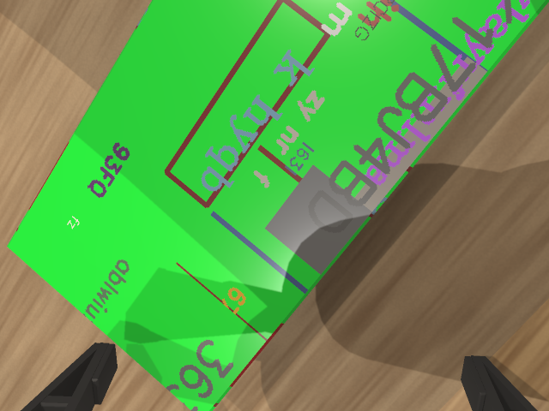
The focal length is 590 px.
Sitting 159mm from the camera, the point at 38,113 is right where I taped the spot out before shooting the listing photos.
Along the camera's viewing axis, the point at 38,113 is 159mm out.
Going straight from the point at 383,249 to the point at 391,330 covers 20mm.
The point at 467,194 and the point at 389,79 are 35mm apart.
